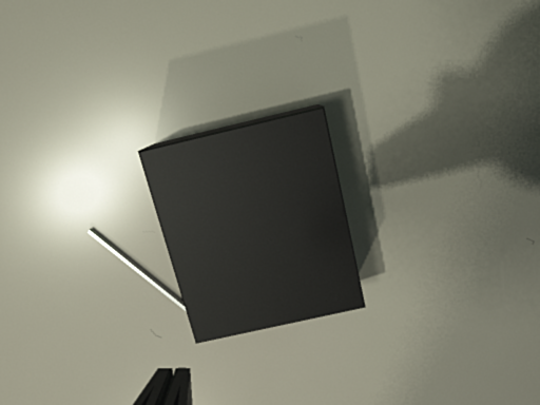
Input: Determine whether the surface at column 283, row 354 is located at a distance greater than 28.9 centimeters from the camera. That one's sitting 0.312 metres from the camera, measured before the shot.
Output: yes
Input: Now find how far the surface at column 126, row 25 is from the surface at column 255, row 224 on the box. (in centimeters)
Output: The distance from the surface at column 255, row 224 on the box to the surface at column 126, row 25 is 13.3 centimeters.
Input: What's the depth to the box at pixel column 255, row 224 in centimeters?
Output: The distance from the camera to the box at pixel column 255, row 224 is 25.3 centimeters.
